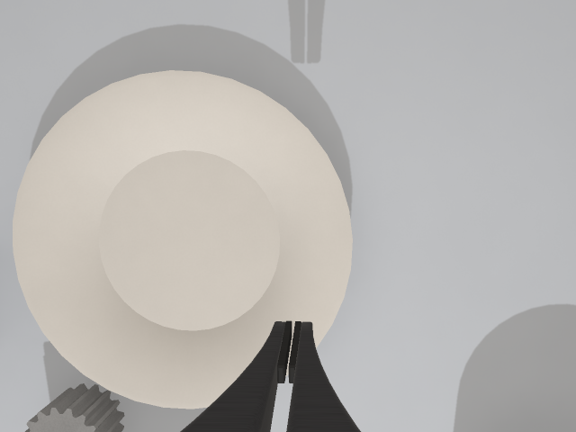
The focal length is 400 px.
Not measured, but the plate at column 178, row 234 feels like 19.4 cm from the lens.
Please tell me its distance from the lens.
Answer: 20 cm
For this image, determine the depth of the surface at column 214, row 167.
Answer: 19.6 cm
